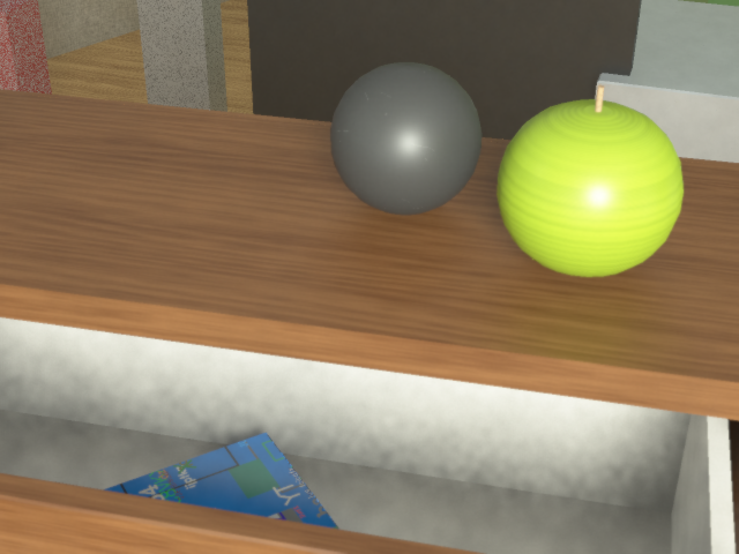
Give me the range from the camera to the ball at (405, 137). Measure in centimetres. 47.7 cm
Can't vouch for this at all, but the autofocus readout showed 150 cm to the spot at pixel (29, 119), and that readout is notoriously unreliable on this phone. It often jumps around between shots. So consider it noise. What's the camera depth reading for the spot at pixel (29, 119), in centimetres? 60.5 cm
